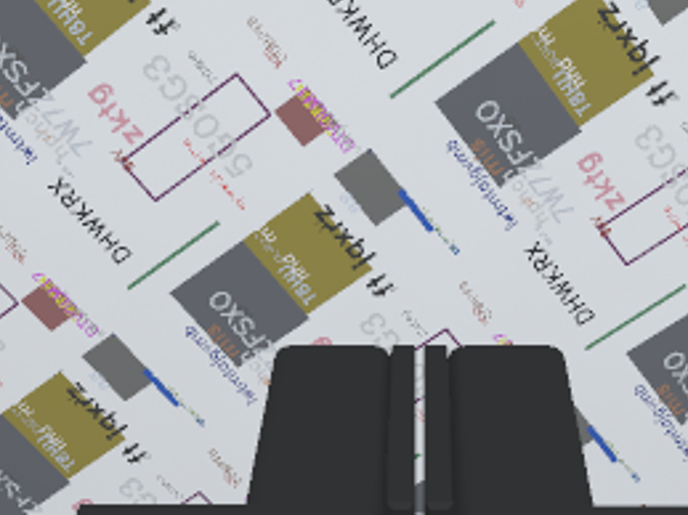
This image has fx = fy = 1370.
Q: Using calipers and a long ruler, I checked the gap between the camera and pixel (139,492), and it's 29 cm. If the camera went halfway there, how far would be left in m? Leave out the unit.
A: 0.145
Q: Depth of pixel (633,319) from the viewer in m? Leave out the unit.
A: 0.268
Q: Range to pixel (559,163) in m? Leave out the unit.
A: 0.256
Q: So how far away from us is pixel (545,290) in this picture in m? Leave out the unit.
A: 0.267
